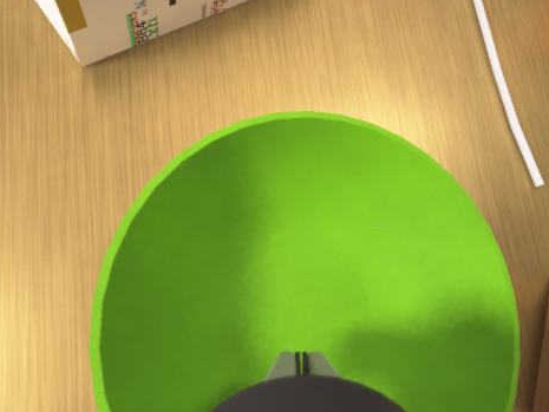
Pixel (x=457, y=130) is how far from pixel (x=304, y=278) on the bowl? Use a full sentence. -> The direct distance between pixel (x=304, y=278) on the bowl and pixel (x=457, y=130) works out to 14.5 cm.
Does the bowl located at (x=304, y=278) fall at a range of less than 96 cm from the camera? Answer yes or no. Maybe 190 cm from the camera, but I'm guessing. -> yes
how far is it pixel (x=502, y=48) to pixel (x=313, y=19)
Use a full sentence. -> Between pixel (x=502, y=48) and pixel (x=313, y=19), the distance is 14.5 cm.
